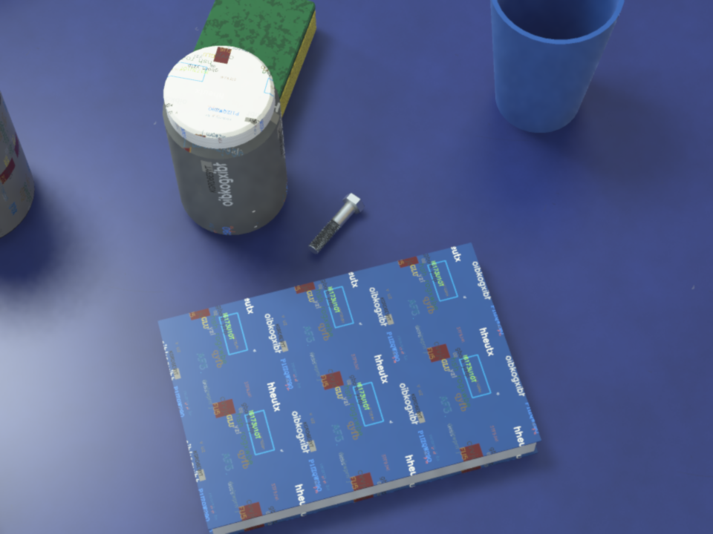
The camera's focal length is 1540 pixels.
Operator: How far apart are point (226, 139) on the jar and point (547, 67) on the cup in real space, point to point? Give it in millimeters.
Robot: 198
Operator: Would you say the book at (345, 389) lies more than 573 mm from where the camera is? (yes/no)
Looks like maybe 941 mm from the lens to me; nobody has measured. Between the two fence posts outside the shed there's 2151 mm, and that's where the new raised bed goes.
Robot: Yes
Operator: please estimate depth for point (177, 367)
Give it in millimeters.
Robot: 897
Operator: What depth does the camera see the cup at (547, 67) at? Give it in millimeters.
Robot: 911
